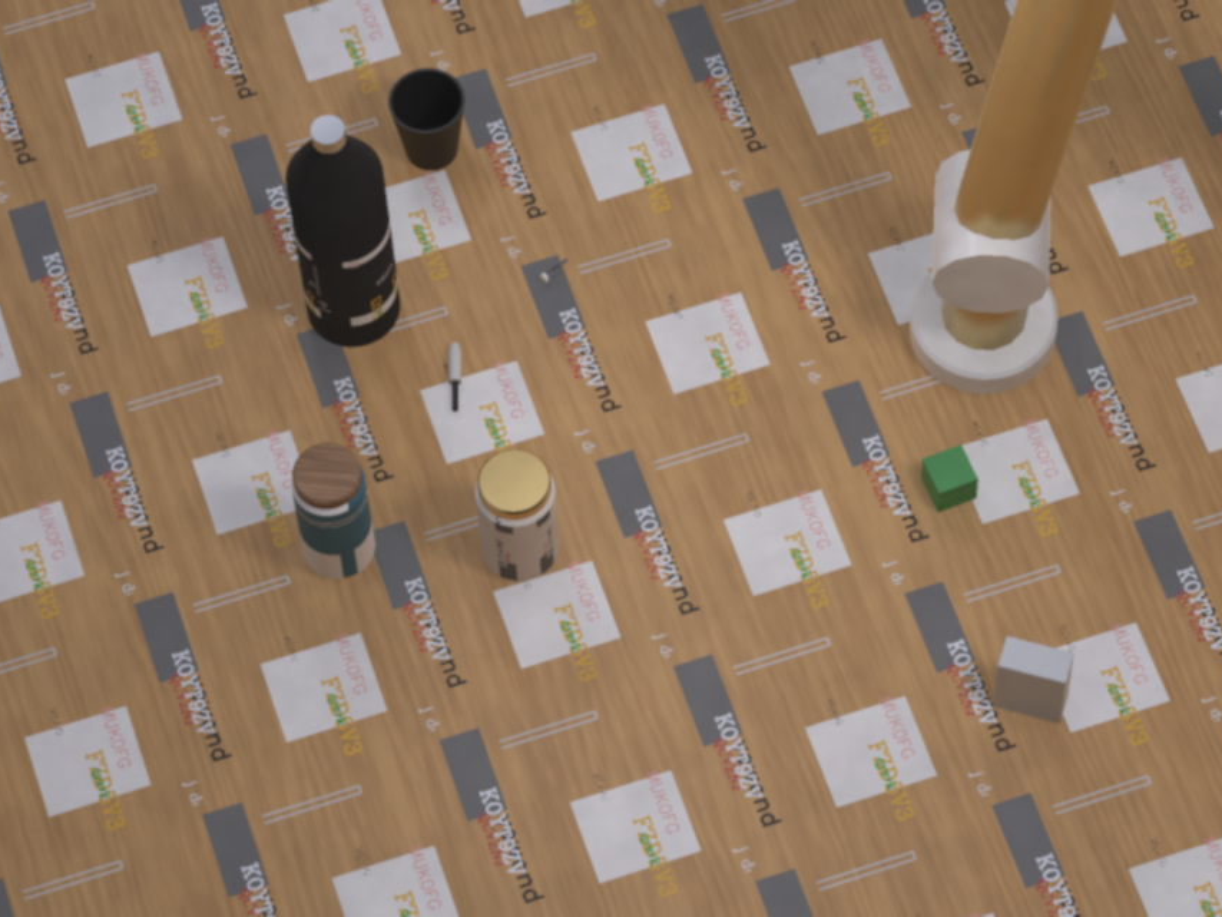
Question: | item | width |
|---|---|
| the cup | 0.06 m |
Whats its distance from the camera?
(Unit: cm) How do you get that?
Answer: Actual size = 6.0 cm (from the question)
Opposite edges: (393, 119), (462, 119)
Size in the image = 462 − 393 = 69 px
Focal length ≈ 4710 px
Distance from the camera = focal length × actual size / size in the image = 4710 × 6.0 / 69 = 409.6 cm
